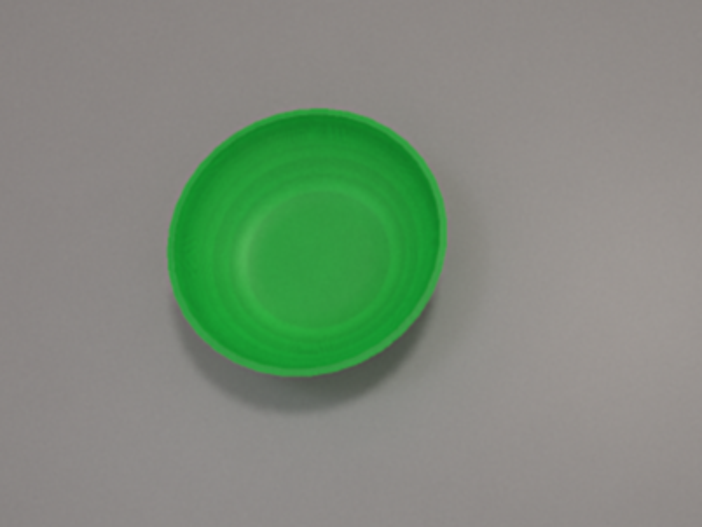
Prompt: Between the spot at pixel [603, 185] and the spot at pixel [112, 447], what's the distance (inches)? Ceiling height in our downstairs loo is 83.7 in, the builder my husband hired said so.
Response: 9.8 in

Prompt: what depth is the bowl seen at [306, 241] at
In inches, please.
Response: 15.9 in

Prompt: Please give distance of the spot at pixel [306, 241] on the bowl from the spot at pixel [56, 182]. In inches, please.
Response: 5.3 in

